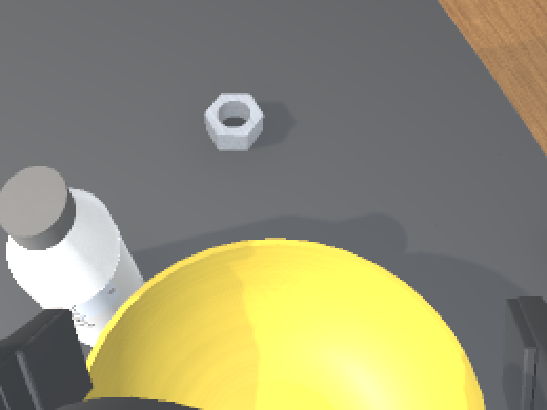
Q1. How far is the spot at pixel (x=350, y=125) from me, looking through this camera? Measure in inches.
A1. Around 14.8 inches.

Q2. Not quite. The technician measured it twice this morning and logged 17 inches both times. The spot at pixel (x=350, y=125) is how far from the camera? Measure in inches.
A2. The camera is 17 inches from the spot at pixel (x=350, y=125).

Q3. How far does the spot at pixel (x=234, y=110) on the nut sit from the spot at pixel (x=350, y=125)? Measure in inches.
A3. I get 3.5 inches.

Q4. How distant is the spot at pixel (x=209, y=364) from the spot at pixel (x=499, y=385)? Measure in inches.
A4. It comes to 7.4 inches.

